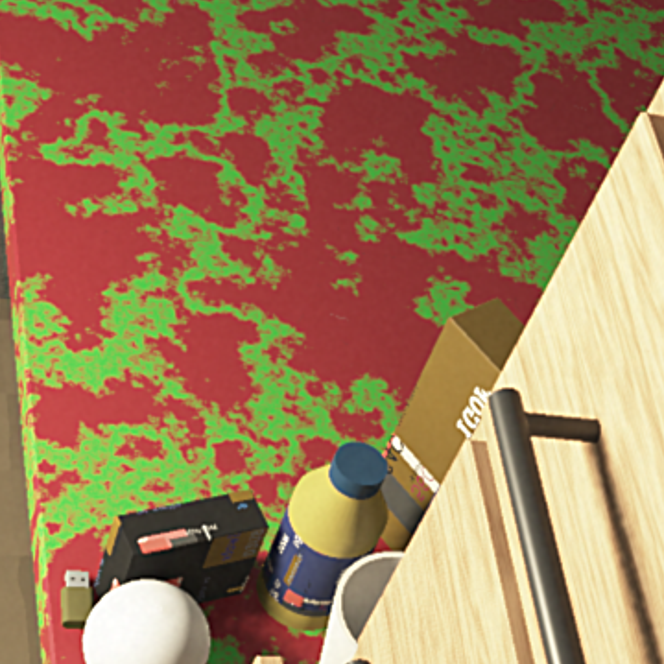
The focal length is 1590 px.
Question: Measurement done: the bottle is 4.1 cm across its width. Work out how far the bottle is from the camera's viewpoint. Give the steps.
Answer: Physical size = 4.1 cm (from the question)
Edge pixels: (284, 514), (367, 555)
Apparent size = sqrt((367 - 284)^2 + (555 - 514)^2) = 93 px
Depth = focal length * physical size / apparent size = 1590 * 4.1 / 93 = 70.1 cm
